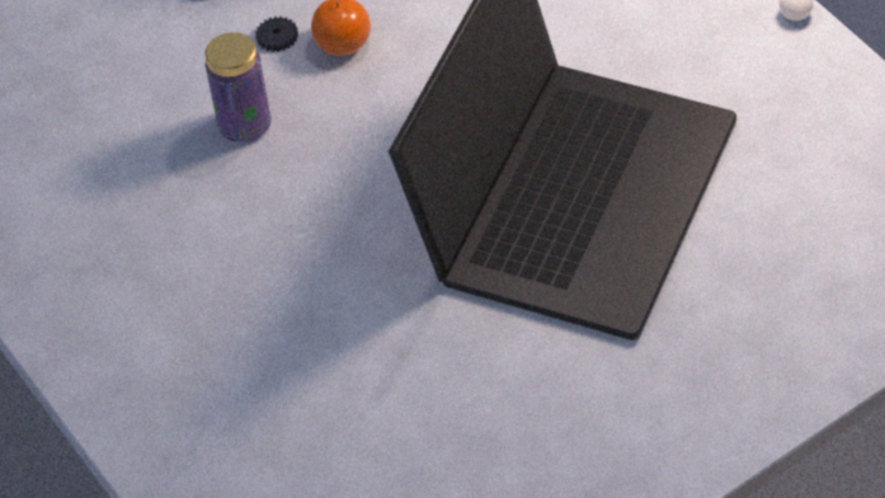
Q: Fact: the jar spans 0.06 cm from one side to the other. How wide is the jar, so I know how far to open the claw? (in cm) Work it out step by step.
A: 0.06 cm can't be right, so I'll go by the picture.
Distance ≈ 288.2 cm
Opposite edges: (211, 92), (264, 81)
Size in the image = √((264 − 211)² + (92 − 81)²) = 54 px
Focal length ≈ 2650 px
Real size = distance × size in the image ÷ focal length = 288.2 × 54 ÷ 2650 = 5.9 cm
